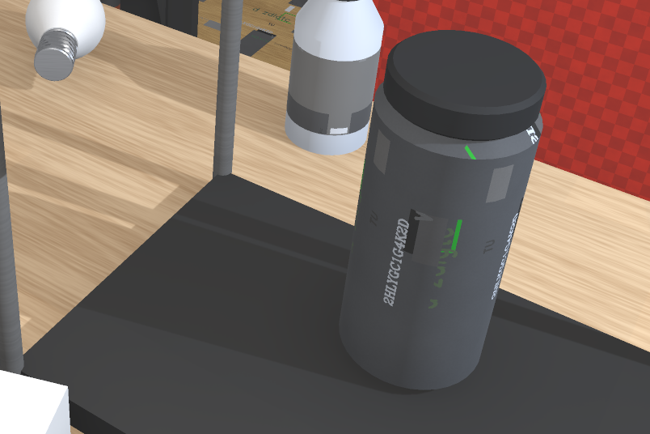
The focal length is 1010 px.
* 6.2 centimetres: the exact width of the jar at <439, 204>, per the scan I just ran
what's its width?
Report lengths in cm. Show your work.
Physical size = 6.2 cm (your figure)
There's nothing to calculate: the width is 6.2 cm.
